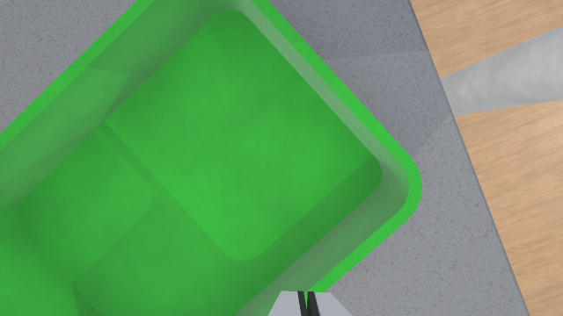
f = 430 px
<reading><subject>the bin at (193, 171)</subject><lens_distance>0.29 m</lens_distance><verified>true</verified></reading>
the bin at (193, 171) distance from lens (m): 0.29
